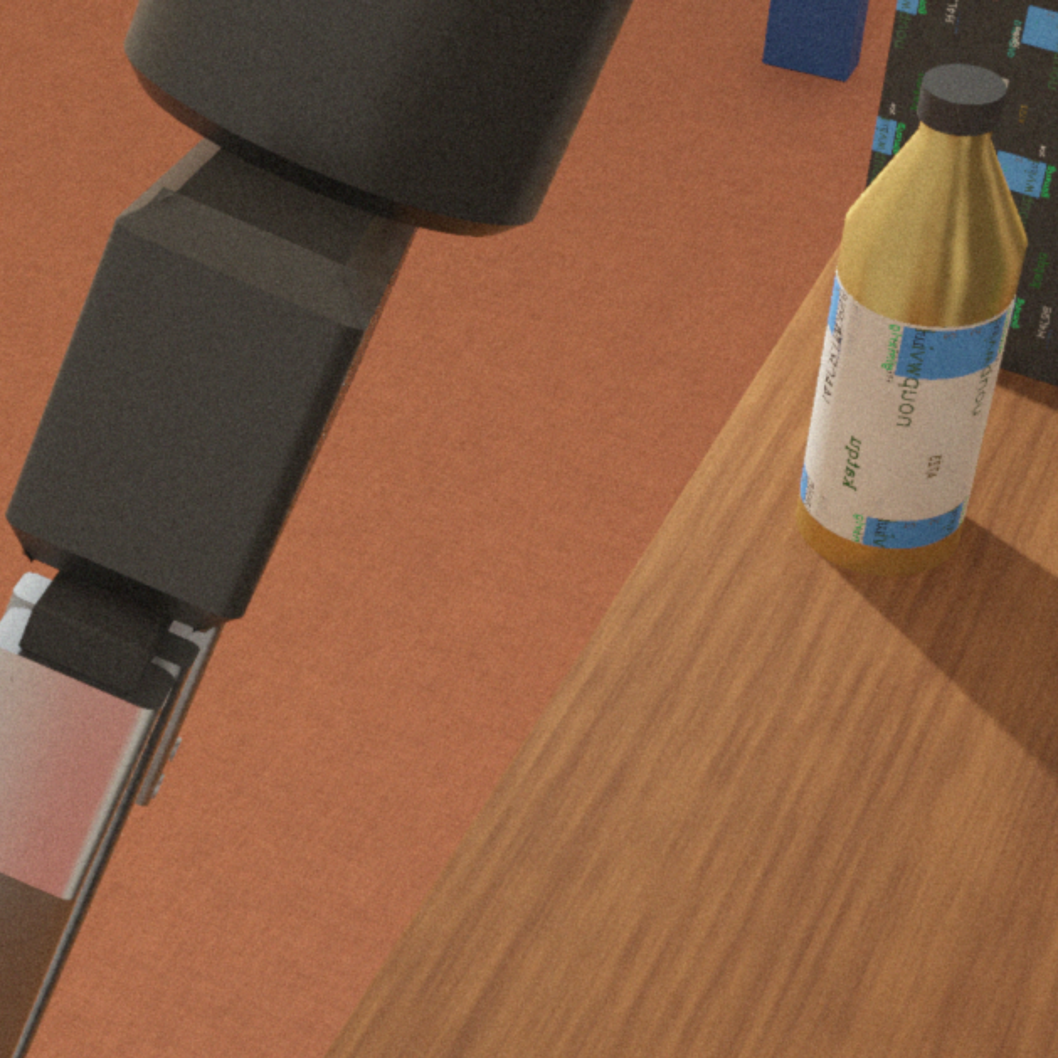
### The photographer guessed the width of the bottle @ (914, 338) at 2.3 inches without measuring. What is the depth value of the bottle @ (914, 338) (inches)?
34.6 inches

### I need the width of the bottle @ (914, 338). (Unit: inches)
2.6 inches

